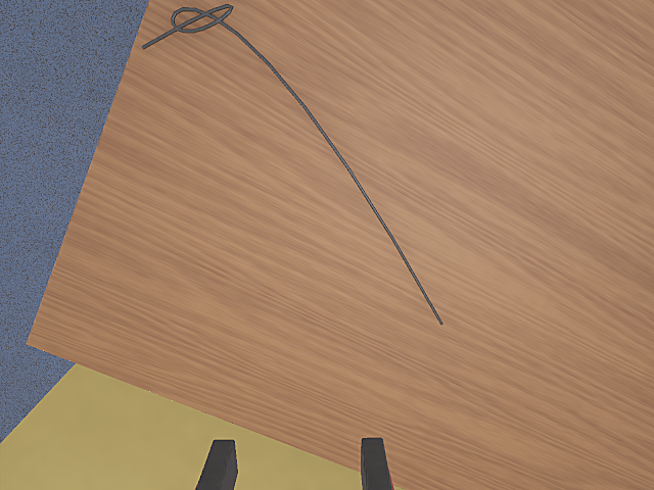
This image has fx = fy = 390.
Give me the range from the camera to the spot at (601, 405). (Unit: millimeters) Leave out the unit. 464
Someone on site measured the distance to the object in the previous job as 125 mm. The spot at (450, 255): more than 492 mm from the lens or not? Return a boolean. False
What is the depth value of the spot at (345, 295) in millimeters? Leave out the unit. 403
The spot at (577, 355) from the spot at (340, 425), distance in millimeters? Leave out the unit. 281
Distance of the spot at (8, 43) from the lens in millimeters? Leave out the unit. 900
